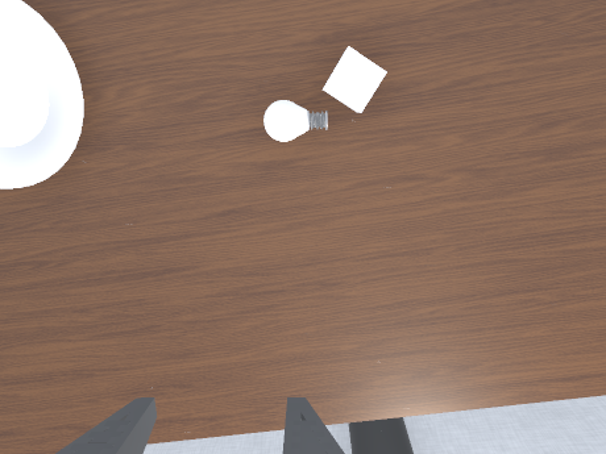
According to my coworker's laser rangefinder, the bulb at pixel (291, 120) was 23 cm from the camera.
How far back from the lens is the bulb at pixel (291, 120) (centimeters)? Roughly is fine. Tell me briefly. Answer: That's 23 cm.
